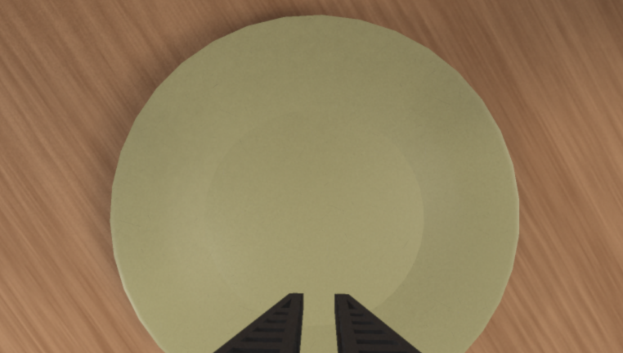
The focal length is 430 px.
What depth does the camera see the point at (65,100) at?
263 millimeters.
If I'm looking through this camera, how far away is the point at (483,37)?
260 millimeters.
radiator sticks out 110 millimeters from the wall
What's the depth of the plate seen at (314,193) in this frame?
266 millimeters.
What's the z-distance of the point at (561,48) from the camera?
261 millimeters.
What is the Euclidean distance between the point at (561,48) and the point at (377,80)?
115 millimeters.
